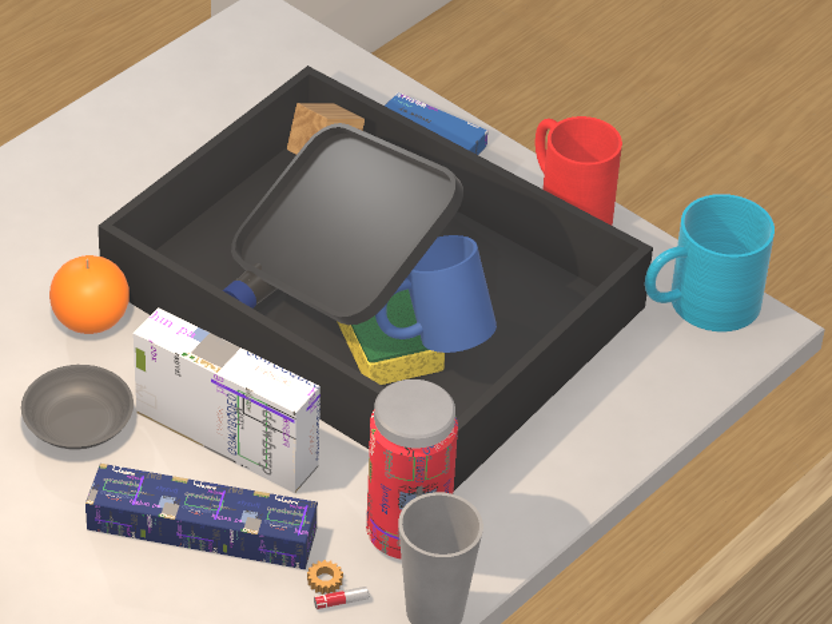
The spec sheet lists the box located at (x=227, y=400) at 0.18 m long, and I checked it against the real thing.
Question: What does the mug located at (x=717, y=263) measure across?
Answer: about 0.09 m

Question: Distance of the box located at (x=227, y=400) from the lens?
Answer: about 2.2 m

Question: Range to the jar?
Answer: about 2.08 m

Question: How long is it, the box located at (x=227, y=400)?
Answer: 0.18 m

